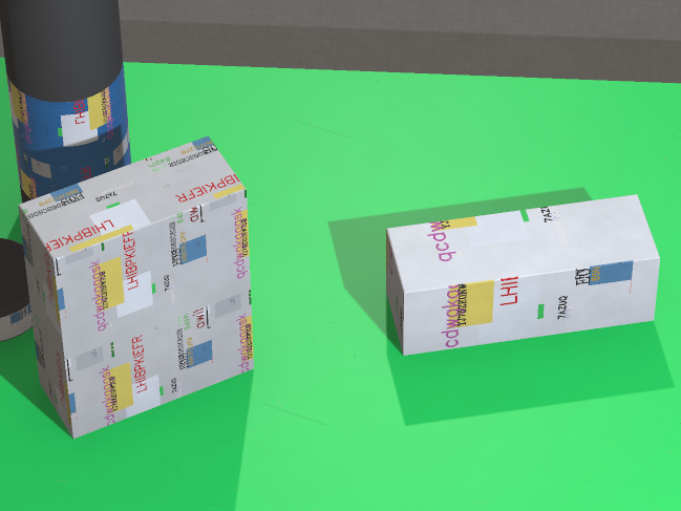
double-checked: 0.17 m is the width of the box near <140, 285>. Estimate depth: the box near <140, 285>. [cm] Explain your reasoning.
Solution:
Real size = 17.0 cm (from the question)
Opposite edges: (33, 326), (248, 248)
Size in pixels = sqrt((248 - 33)**2 + (326 - 248)**2) = 229 px
Focal length ~ 2970 px
Depth = focal length * real size / size in pixels = 2970 * 17.0 / 229 = 220.5 cm
